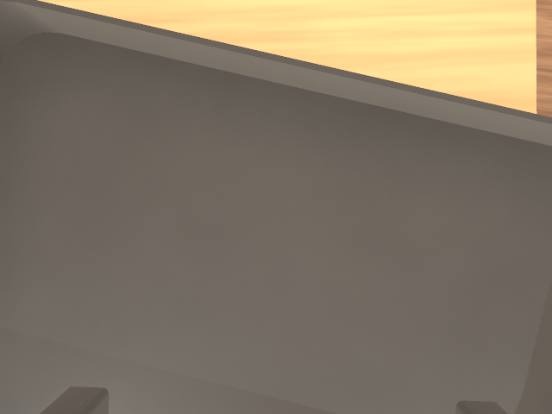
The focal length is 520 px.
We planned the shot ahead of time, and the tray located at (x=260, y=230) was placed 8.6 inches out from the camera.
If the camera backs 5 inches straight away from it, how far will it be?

13.6 inches

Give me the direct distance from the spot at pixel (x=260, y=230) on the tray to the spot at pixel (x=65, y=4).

5.1 inches

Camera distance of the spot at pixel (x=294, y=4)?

8.6 inches

